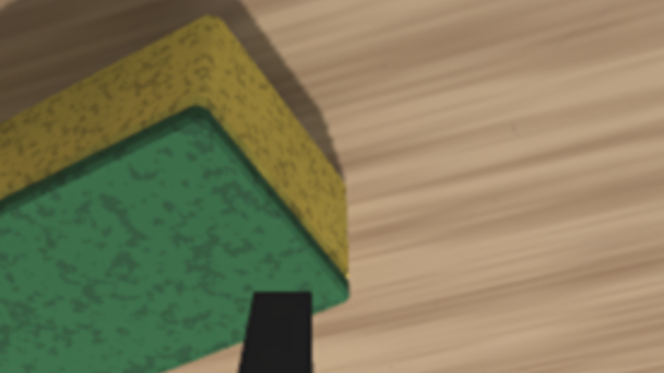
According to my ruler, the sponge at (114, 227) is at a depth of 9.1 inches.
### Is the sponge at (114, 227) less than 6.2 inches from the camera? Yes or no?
No

